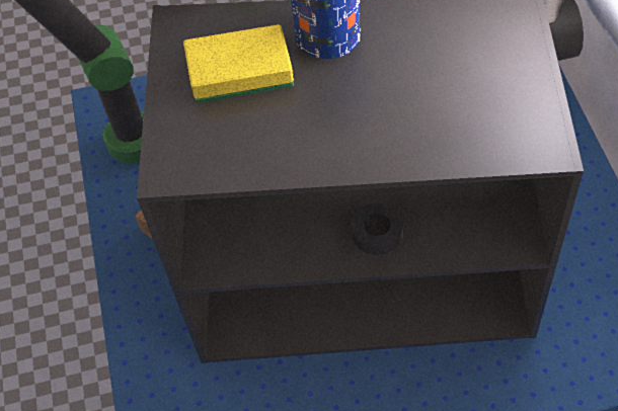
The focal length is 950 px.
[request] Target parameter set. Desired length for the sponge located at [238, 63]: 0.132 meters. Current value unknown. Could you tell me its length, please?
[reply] approximately 0.106 meters
